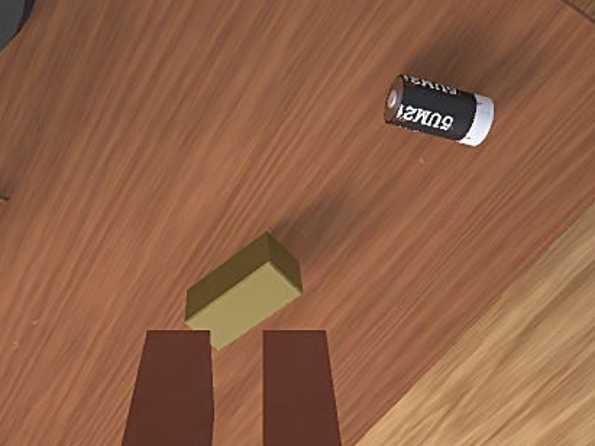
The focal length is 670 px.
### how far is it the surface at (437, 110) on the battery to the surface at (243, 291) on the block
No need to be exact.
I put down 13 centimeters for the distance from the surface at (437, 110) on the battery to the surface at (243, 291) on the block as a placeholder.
Around 15 centimeters.

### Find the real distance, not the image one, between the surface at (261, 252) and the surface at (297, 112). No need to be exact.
I get 8 centimeters.

